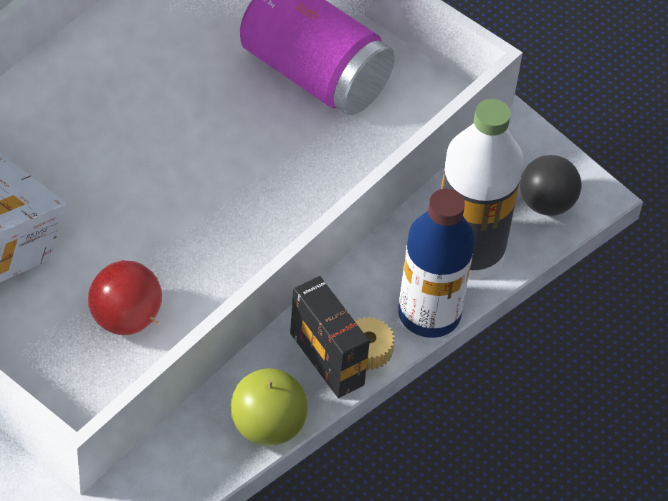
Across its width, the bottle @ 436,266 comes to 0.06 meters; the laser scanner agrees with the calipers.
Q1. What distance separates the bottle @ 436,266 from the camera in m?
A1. Approx. 1.98 meters.

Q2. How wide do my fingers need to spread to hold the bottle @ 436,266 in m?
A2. 0.06 meters.

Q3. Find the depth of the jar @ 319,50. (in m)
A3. Approx. 2.18 meters.

